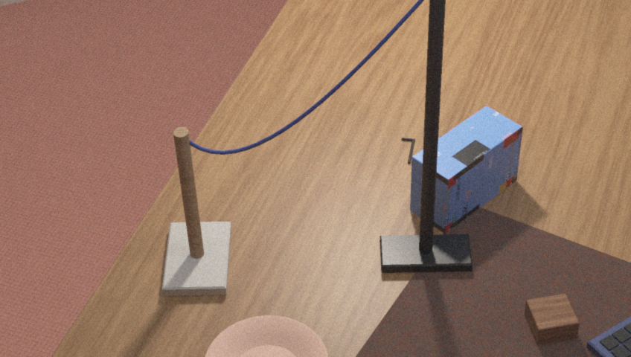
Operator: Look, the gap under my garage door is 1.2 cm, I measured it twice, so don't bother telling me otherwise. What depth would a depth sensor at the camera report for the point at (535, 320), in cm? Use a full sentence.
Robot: The range from the camera to the point at (535, 320) is 145 cm.
